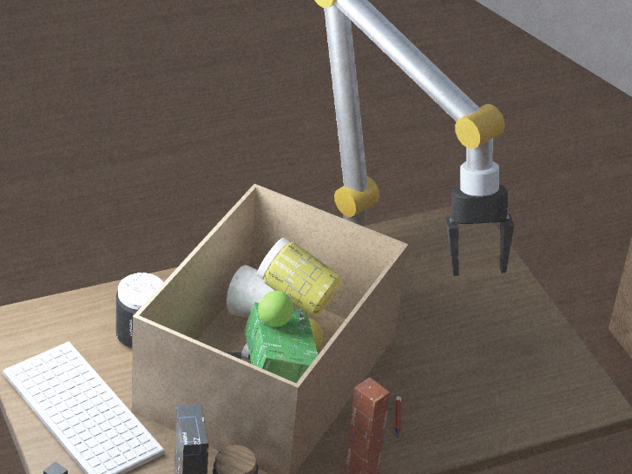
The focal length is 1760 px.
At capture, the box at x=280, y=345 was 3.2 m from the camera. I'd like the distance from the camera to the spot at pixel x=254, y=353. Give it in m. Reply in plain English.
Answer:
The spot at pixel x=254, y=353 has a depth from the camera of 3.23 m.
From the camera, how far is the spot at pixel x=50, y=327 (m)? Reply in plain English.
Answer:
The depth at the spot at pixel x=50, y=327 is 3.42 m.
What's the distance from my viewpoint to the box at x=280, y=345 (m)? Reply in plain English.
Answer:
The box at x=280, y=345 sits 3.2 m from the camera.
